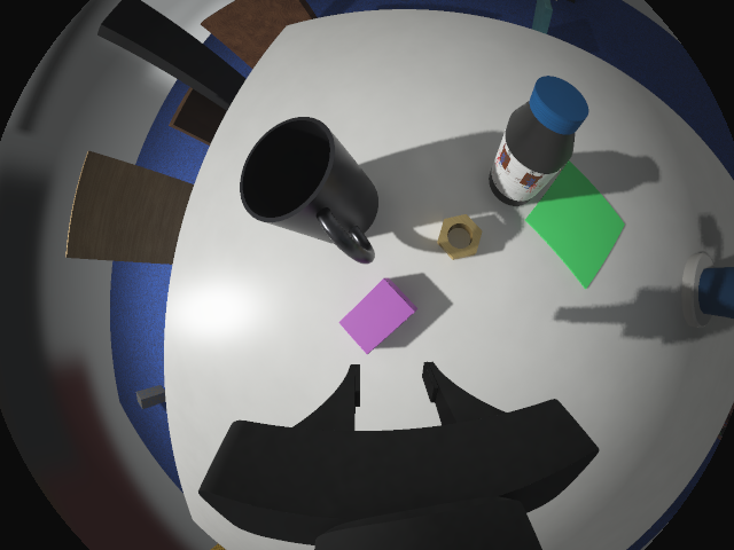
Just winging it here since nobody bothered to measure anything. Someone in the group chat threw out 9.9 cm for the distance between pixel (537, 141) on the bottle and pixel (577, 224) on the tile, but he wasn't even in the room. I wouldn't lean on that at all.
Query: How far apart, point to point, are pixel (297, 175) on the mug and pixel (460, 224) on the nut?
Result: Straight-line distance, pixel (297, 175) on the mug to pixel (460, 224) on the nut: 14.6 cm.
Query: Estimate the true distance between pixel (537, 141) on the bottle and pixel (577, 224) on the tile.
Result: The vector from pixel (537, 141) on the bottle to pixel (577, 224) on the tile has a length of 12 cm.
